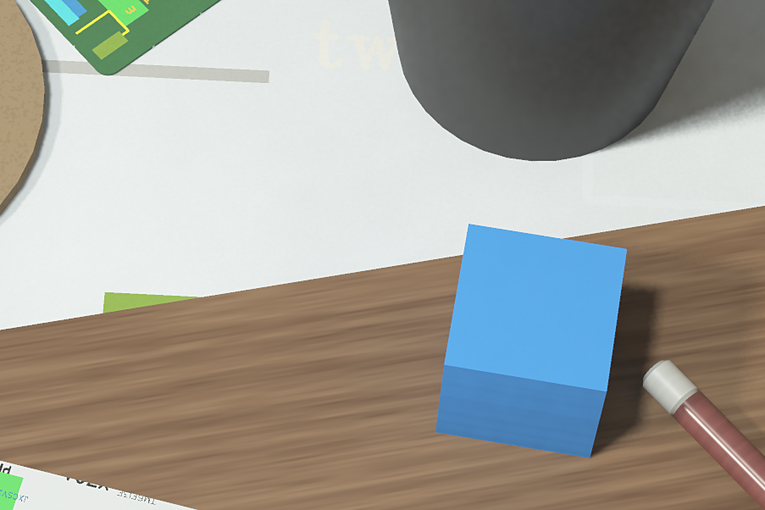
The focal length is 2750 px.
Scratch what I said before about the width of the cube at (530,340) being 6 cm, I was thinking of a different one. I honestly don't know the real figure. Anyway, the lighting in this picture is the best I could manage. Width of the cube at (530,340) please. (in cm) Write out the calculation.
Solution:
Depth ≈ 55.3 cm
Edges: (451, 327), (610, 354)
Span in the image = √((610 − 451)² + (354 − 327)²) = 161 px
True span = depth × span in the image ÷ focal length = 55.3 × 161 ÷ 2750 = 3.2 cm
